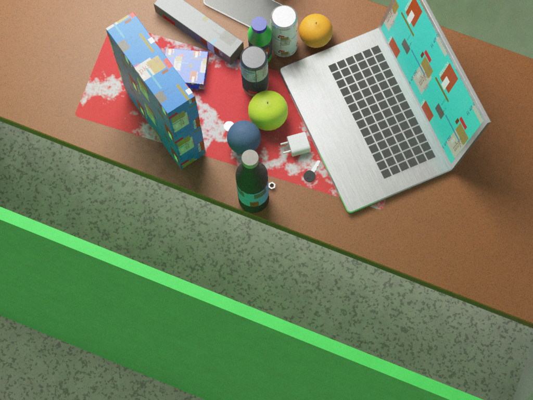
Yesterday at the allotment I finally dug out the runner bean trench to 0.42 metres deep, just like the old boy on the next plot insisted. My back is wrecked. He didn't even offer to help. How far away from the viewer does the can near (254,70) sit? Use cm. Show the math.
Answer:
Physical size ≈ 5.2 cm
Edges: (241, 71), (267, 69)
Apparent size = √((267 - 241)² + (71 - 69)²) = 26 px
Focal length ≈ 1240 px
Depth = focal length · physical size / apparent size = 1240 · 5.2 / 26 = 248.0 cm
